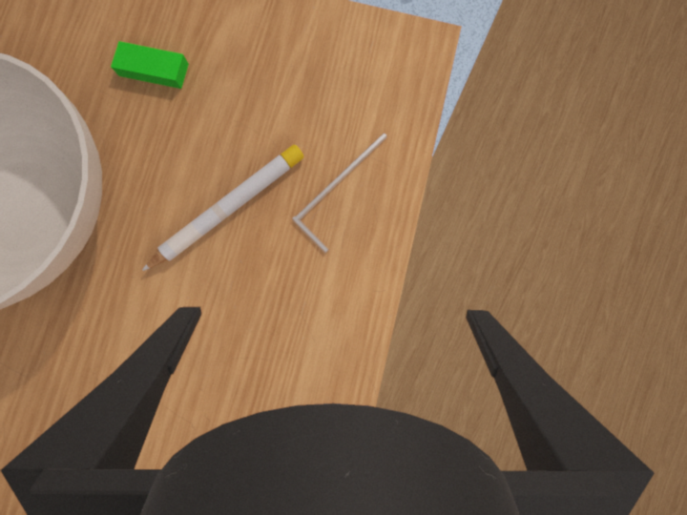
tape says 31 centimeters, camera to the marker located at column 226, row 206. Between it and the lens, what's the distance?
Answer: 31 centimeters
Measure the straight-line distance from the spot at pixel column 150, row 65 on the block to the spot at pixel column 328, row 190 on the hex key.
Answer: 17.1 centimeters
